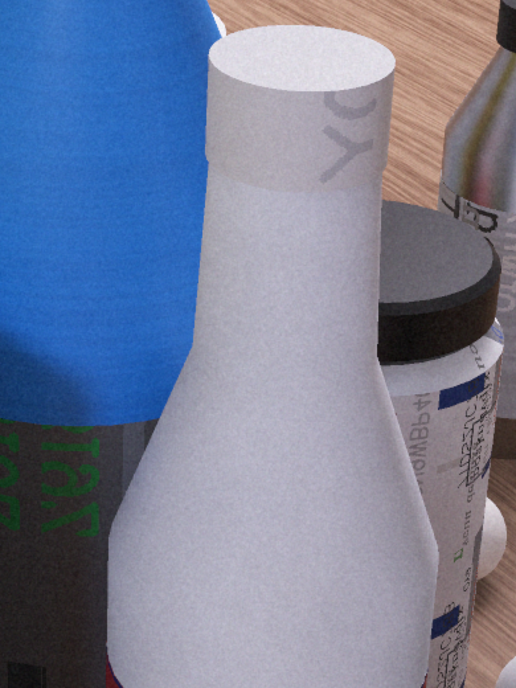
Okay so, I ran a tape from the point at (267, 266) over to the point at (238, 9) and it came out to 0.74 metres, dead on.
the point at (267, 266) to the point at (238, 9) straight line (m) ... 0.74
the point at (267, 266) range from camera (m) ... 0.369
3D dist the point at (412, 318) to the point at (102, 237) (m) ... 0.096
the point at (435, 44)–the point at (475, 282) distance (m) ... 0.589
